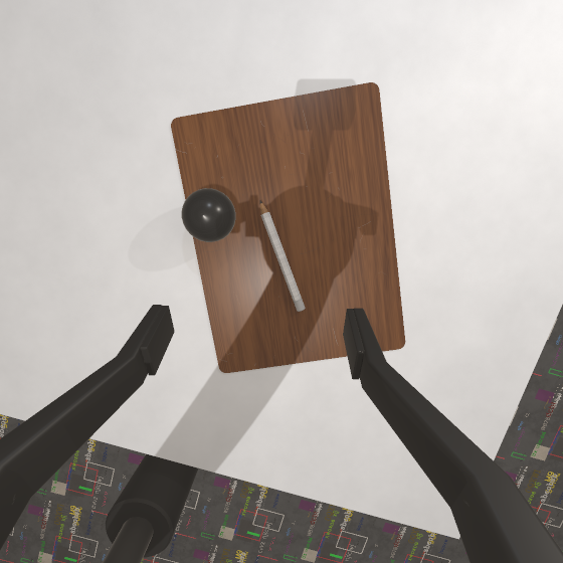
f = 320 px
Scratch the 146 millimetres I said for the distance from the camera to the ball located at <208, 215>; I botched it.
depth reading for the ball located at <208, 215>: 320 millimetres
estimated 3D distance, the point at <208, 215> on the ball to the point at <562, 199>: 393 millimetres
